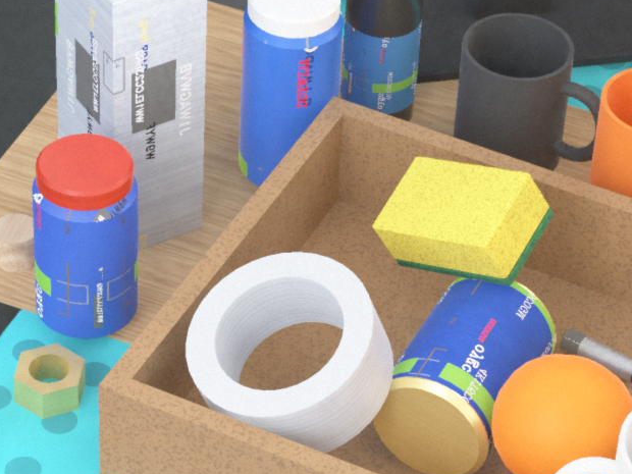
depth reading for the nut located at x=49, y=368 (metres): 1.6
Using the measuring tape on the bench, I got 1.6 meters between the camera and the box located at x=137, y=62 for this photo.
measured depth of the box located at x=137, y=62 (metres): 1.6
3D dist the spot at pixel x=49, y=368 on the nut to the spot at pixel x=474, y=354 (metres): 0.3
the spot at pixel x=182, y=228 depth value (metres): 1.7
